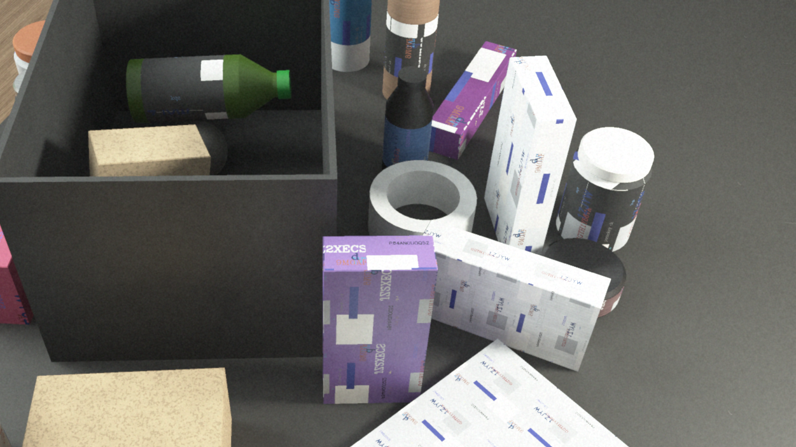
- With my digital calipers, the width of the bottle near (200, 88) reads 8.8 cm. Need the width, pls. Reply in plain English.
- 8.8 cm
